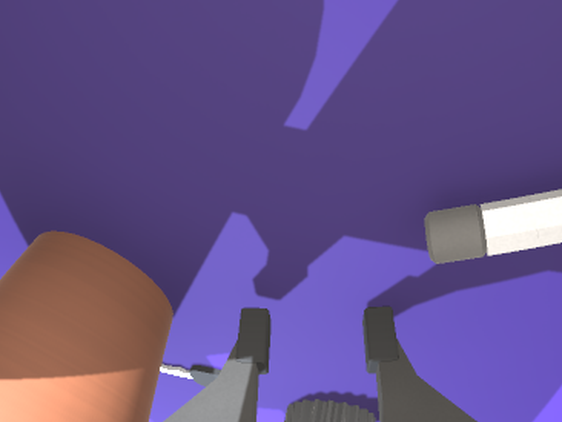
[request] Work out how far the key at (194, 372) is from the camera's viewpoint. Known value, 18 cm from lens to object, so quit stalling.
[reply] It's 18 cm.
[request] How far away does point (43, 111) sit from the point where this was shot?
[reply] That's 9.3 cm.
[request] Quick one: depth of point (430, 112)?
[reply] The camera is 7.3 cm from point (430, 112).
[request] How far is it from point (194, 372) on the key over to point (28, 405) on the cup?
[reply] I get 10 cm.
